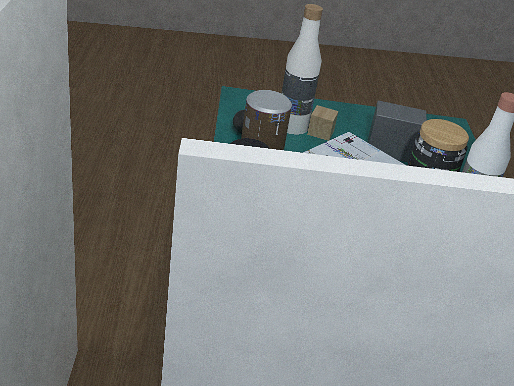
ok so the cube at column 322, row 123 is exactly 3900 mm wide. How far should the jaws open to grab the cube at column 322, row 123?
About 46 mm, going by the photo. Is 3900 mm a typo?

